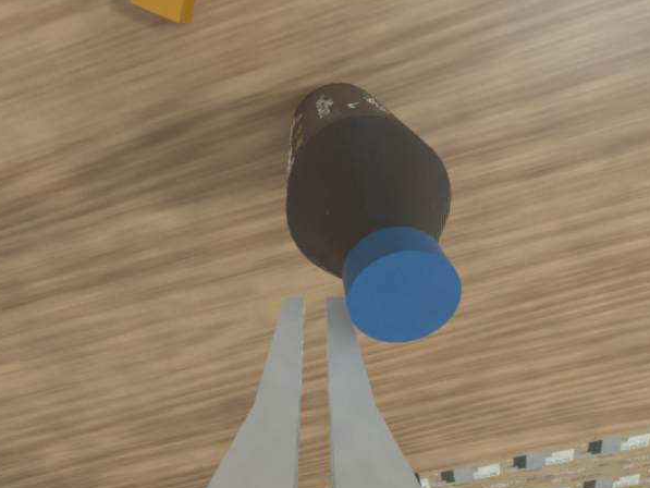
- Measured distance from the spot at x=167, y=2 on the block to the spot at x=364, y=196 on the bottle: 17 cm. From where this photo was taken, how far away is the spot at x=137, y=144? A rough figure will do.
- 26 cm.
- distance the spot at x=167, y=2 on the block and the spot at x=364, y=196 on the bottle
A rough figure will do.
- 17 cm.
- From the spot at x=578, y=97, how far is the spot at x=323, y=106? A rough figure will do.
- 19 cm.
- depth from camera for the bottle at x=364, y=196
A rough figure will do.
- 12 cm.
